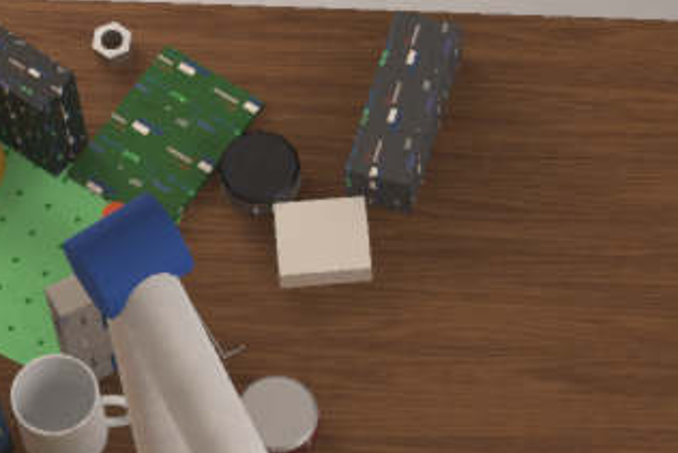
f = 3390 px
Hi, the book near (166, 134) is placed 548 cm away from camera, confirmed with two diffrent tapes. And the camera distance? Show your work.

Depth = 548.0 cm, as given
There's nothing to calculate: the depth is 548.0 cm.
